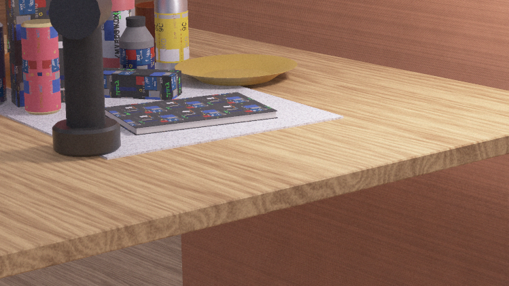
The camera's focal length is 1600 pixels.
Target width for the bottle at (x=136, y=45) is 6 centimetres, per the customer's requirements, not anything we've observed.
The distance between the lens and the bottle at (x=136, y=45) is 245 centimetres.
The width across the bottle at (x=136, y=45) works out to 5 centimetres.
